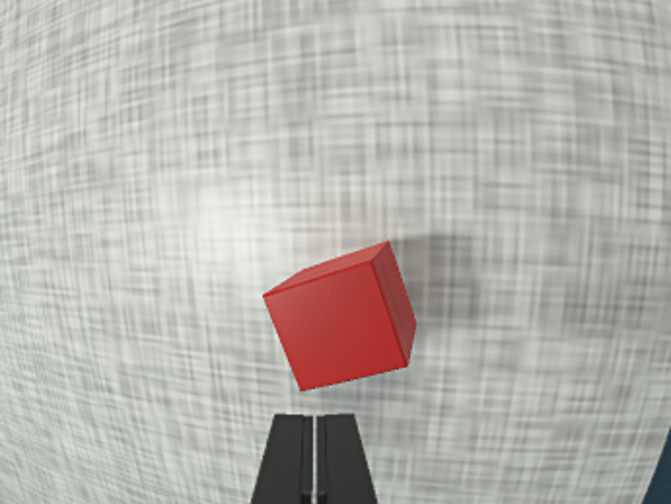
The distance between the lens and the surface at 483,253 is 19.2 centimeters.
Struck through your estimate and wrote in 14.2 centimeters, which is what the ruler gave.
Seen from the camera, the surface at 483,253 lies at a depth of 14.2 centimeters.
